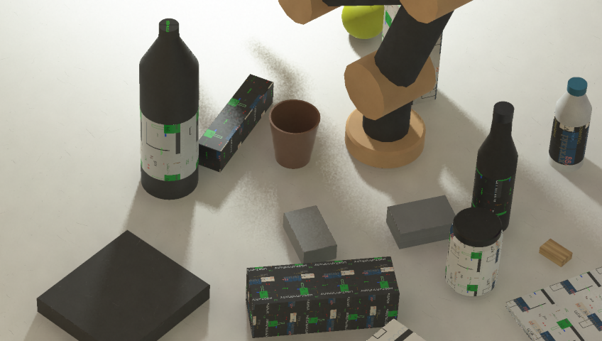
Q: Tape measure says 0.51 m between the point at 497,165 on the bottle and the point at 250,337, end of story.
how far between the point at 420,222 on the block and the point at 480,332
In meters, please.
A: About 0.24 m.
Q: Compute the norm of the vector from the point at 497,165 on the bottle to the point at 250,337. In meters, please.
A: 0.51 m.
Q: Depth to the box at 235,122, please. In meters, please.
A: About 4.18 m.
